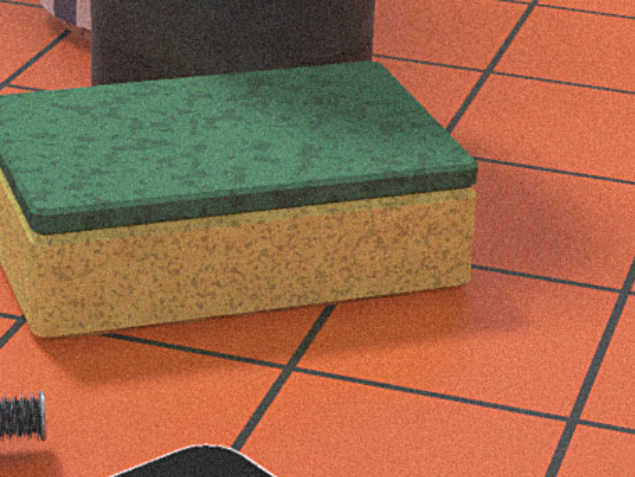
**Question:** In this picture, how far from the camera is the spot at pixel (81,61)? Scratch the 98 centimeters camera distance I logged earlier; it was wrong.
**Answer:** About 60.5 centimeters from the camera.

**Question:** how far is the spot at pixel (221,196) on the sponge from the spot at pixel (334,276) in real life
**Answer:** Just about 3.4 centimeters.

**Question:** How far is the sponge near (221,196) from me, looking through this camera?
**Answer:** Approximately 45.9 centimeters.

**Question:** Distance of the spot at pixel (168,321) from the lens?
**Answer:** The spot at pixel (168,321) sits about 46.7 centimeters away.

